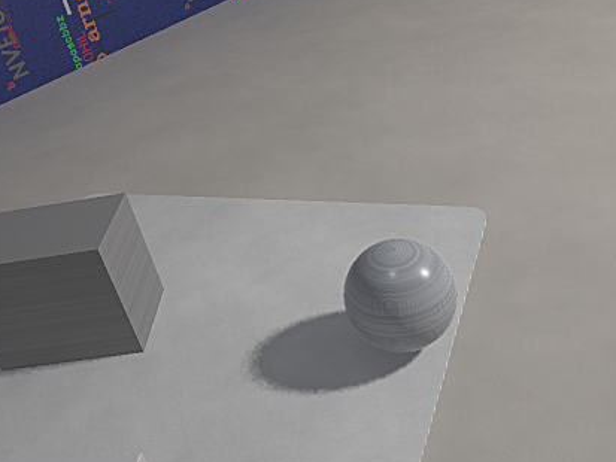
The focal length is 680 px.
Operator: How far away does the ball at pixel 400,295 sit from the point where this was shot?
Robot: Around 267 millimeters
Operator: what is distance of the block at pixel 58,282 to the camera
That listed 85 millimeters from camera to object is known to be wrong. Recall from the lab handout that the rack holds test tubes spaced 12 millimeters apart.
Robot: Around 309 millimeters
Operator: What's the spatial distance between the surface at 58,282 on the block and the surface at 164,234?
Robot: Around 115 millimeters
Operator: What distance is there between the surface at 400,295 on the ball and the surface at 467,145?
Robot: Around 205 millimeters
